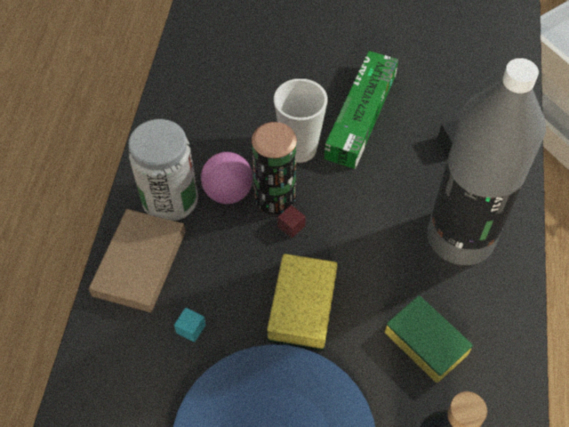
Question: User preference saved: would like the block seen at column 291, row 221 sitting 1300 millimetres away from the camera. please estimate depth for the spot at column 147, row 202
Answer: 1005 millimetres

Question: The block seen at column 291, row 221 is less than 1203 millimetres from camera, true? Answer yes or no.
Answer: yes

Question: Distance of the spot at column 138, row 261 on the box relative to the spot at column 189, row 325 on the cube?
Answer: 112 millimetres

